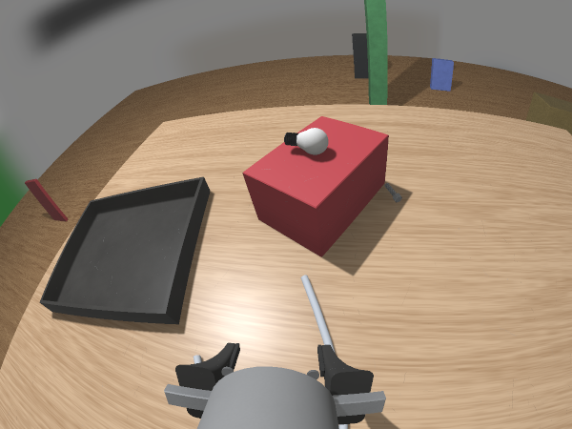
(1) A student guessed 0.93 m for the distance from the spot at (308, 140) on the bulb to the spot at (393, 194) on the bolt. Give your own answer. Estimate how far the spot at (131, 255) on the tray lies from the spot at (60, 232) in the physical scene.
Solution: 2.441 m
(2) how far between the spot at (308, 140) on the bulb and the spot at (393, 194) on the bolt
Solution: 0.126 m
